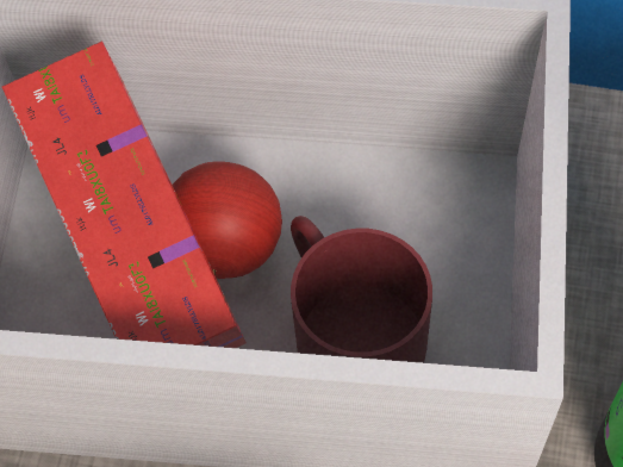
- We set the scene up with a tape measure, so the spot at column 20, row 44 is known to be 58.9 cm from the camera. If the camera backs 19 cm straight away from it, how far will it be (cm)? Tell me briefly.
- That comes to 77.9 cm.
